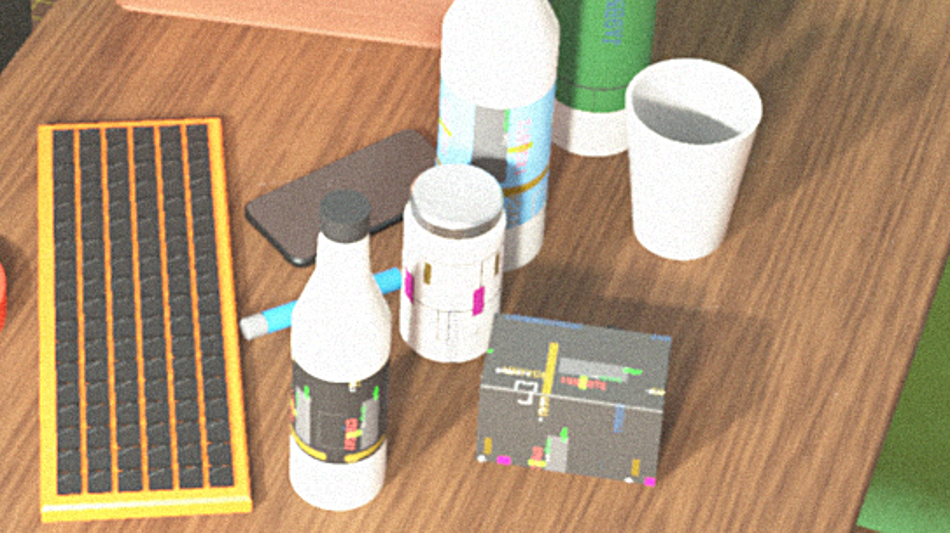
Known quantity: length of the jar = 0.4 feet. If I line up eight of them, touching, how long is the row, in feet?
3.2
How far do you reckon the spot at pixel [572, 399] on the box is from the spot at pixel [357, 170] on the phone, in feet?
0.9
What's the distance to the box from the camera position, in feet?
5.7
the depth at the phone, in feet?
6.5
